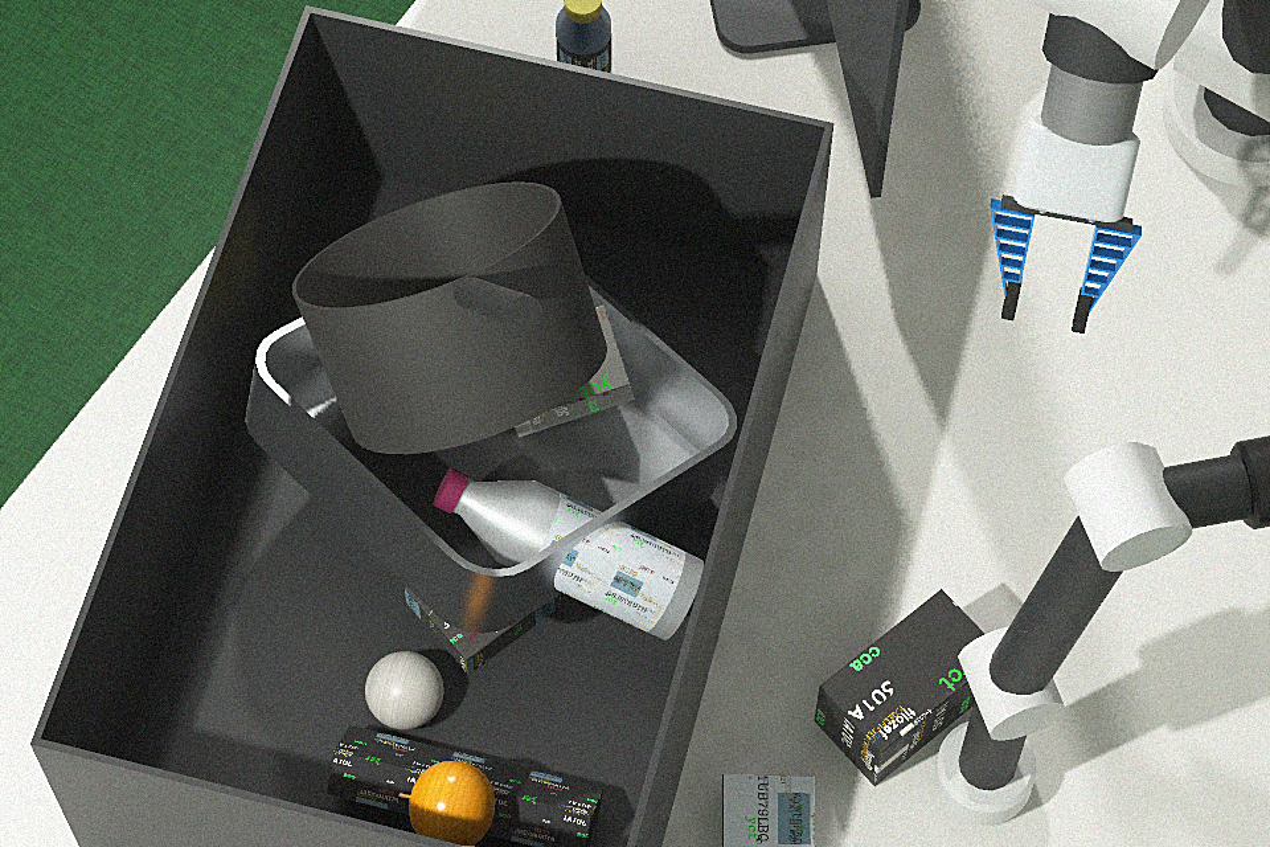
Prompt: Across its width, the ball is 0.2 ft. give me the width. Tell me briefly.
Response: You said it's 0.2 ft.

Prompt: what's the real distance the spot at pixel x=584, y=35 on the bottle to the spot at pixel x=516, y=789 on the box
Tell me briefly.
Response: Straight line: 2.2 ft.

